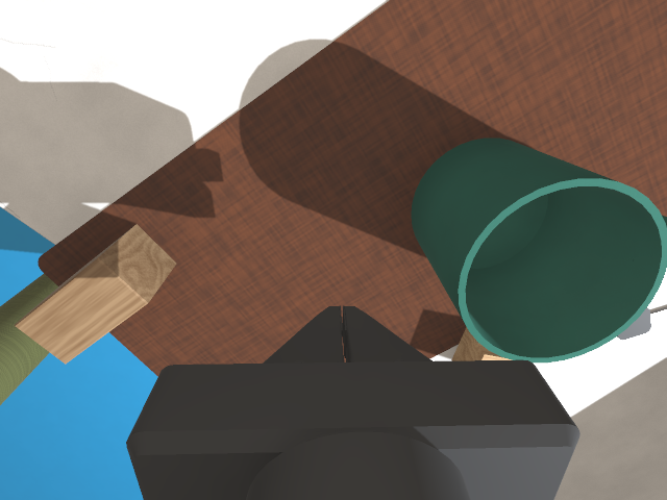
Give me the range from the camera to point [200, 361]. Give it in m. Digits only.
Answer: 0.288
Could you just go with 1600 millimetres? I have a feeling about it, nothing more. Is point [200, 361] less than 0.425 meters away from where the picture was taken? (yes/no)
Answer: yes
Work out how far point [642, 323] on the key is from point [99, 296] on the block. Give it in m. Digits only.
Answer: 0.348
